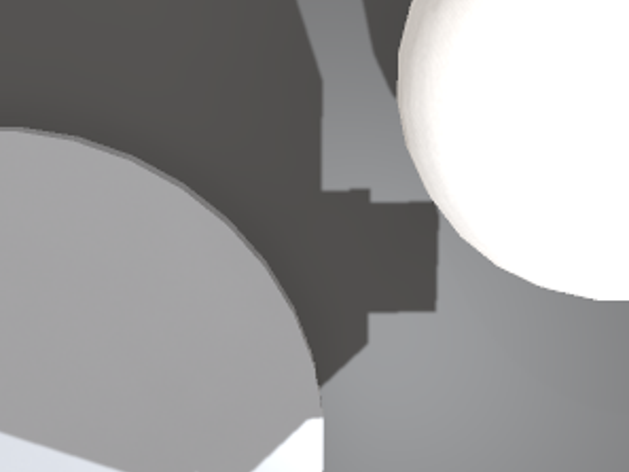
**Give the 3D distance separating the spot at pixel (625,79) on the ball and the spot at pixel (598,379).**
I get 81 mm.

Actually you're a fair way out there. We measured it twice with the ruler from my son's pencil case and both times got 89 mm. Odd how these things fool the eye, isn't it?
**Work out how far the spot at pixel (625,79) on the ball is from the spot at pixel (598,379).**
89 mm, going by the figure you gave.

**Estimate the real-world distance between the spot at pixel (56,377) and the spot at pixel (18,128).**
44 mm

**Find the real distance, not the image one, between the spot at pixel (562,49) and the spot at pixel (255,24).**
It comes to 69 mm.

